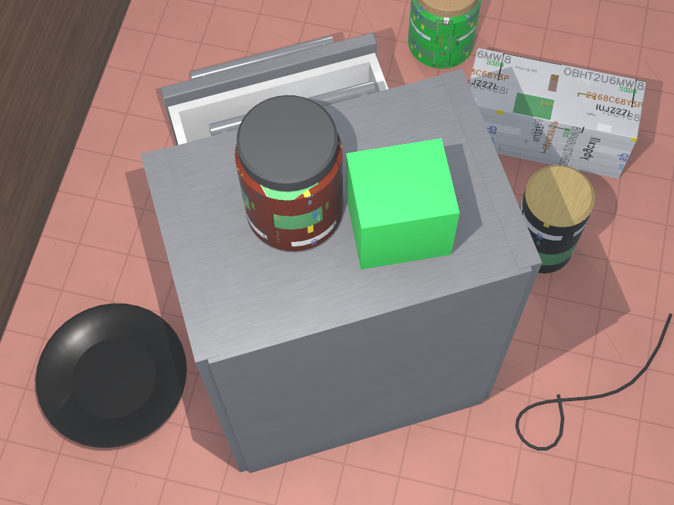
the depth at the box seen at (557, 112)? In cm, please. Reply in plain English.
Close to 112.9 cm.
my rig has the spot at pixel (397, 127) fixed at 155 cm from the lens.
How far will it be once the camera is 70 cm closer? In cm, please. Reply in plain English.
That would be 85 cm.
